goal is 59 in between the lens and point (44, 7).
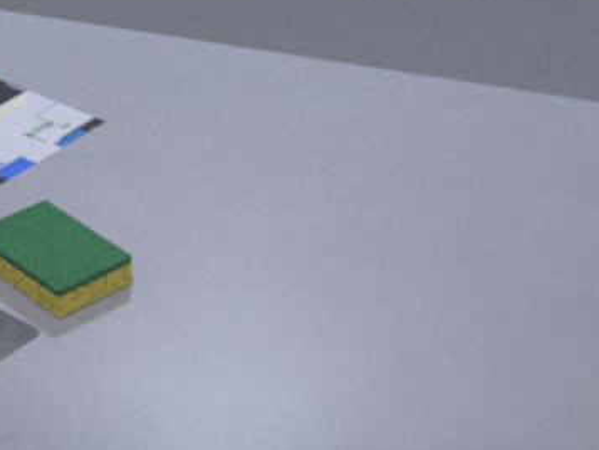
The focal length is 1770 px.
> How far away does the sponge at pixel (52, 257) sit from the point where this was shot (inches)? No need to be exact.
49
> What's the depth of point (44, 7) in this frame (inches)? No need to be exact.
147
